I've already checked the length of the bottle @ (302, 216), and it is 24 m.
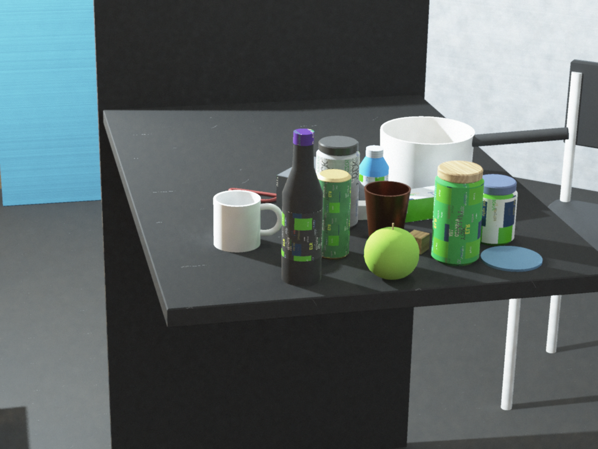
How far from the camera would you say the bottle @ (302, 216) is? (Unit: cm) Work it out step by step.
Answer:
24 m can't be right, so I'll go by the picture.
True size ~ 23.7 cm
Opposite edges: (301, 286), (303, 128)
Size in the image = sqrt((303 - 301)**2 + (286 - 128)**2) = 158 px
Focal length ~ 1330 px
Depth = focal length * true size / size in the image = 1330 * 23.7 / 158 = 199.5 cm
